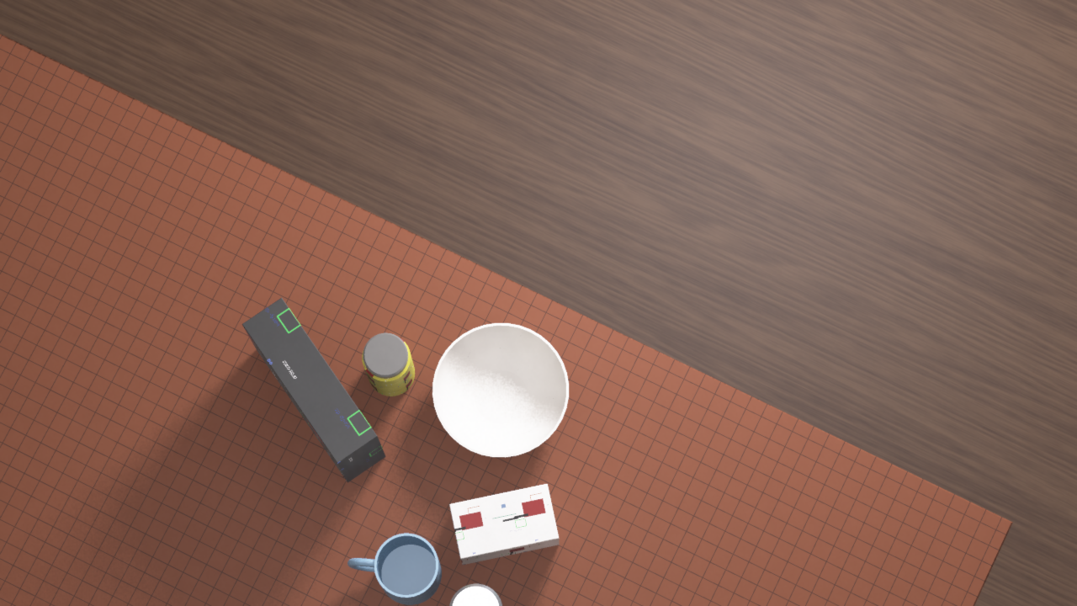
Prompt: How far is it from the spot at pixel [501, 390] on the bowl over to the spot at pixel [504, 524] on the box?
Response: About 0.19 metres.

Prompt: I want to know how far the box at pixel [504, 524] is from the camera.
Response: About 3.36 metres.

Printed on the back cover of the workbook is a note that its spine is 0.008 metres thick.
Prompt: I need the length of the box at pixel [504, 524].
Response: About 0.12 metres.

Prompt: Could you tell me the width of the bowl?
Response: About 0.17 metres.

